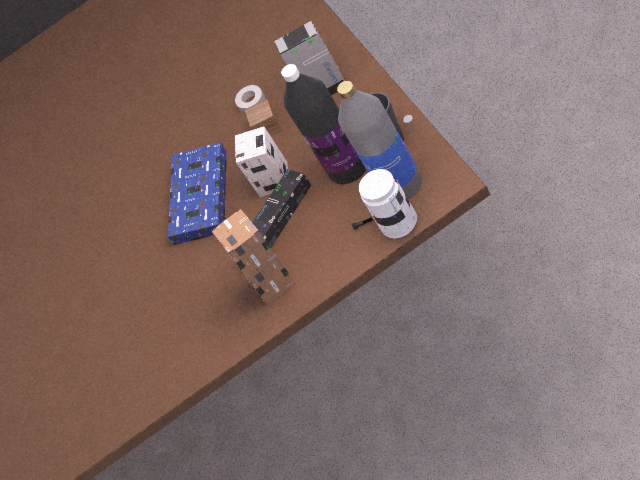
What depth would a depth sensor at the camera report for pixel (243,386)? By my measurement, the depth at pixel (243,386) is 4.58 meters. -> 4.58 meters
